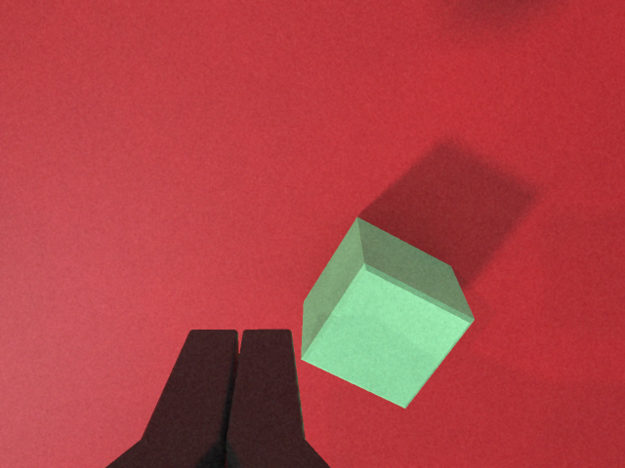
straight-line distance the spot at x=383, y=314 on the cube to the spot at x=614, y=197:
80mm
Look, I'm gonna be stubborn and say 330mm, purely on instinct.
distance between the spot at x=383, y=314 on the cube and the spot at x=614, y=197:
80mm
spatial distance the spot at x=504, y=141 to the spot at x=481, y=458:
117mm
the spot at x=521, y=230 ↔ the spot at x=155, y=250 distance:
112mm
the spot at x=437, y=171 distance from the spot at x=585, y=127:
42mm
